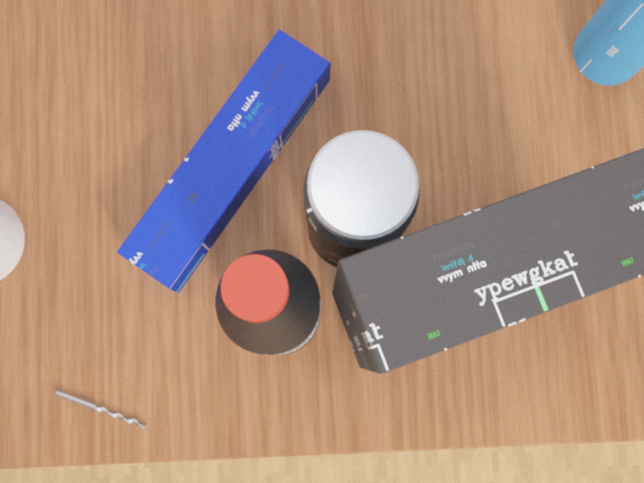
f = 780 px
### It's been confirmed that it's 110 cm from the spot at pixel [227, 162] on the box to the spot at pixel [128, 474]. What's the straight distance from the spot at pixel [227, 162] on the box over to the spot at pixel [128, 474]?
That's given as 110 cm.

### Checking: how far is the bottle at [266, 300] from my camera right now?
39.4 cm.

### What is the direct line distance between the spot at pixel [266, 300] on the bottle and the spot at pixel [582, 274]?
It comes to 17.2 cm.

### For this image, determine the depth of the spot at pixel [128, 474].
The camera is 154.3 cm from the spot at pixel [128, 474].

